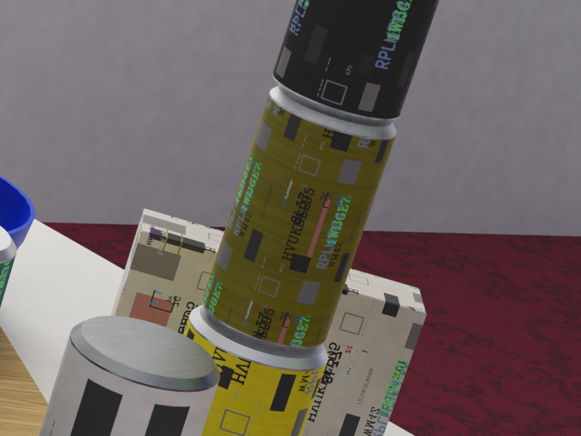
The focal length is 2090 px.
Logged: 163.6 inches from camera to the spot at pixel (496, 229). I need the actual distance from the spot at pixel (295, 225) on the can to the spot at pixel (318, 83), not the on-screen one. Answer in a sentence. It comes to 2.2 inches.
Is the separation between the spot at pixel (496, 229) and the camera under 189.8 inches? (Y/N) Y
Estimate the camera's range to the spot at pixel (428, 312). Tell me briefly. Depth: 139.5 inches.
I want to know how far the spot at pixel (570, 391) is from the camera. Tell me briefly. Depth: 133.5 inches.
